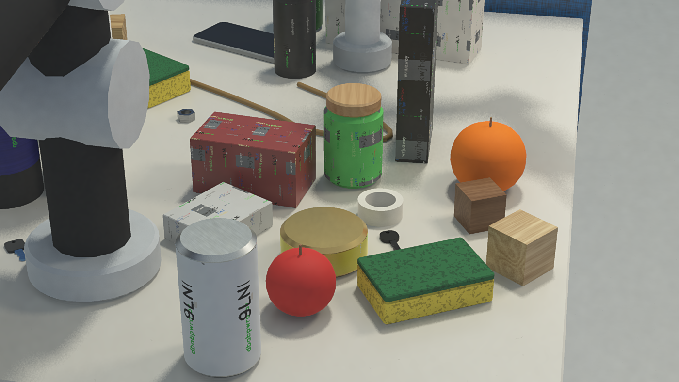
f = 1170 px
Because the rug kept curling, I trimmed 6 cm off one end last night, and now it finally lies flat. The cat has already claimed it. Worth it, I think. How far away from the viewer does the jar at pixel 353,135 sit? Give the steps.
Actual size ≈ 6.3 cm
Edge pixels: (324, 135), (382, 135)
Size in the image = 382 - 324 = 58 px
Distance = focal length * actual size / size in the image = 1170 * 6.3 / 58 = 127.1 cm
